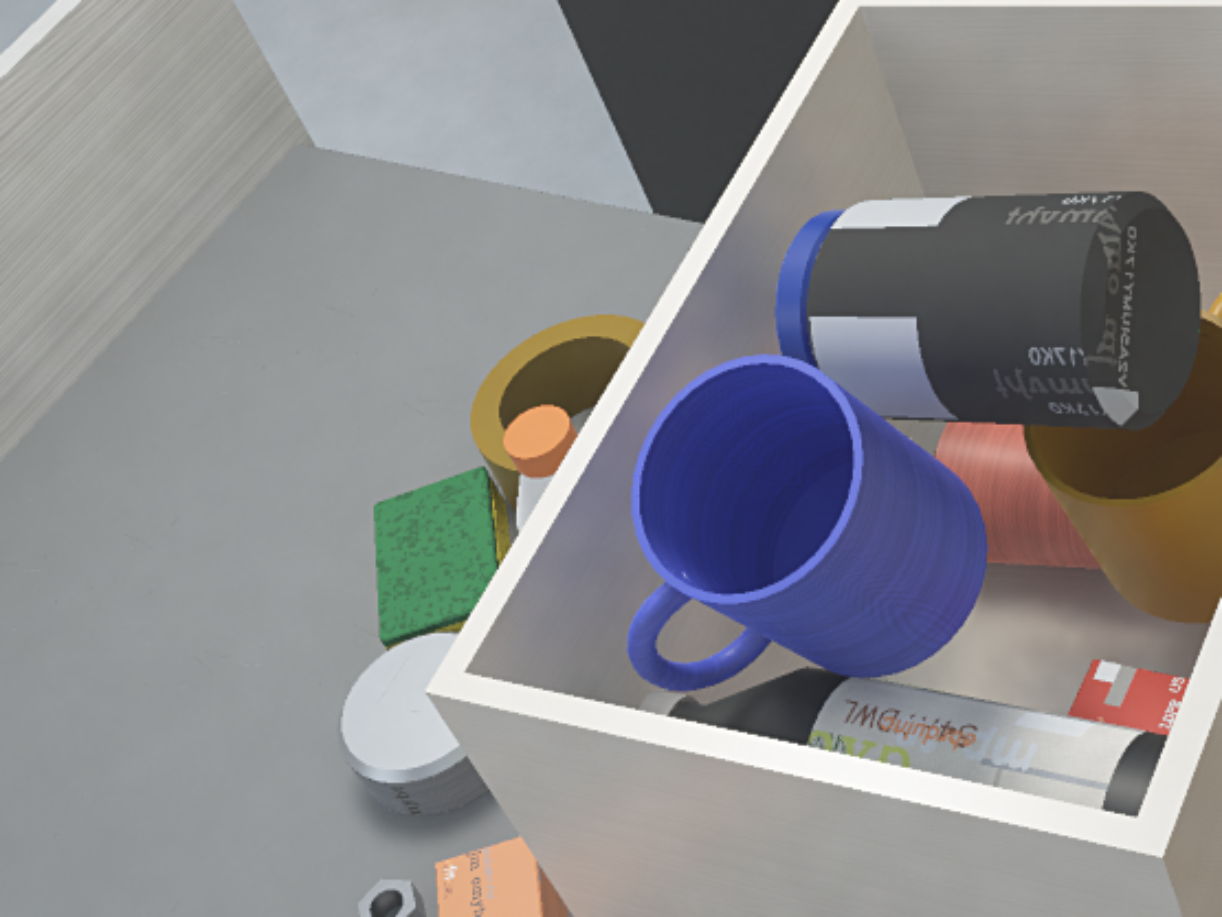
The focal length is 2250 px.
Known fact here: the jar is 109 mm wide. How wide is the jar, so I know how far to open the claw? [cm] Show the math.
Real size = 10.9 cm (from the question)
No estimate is needed, so the answer is 10.9 cm.
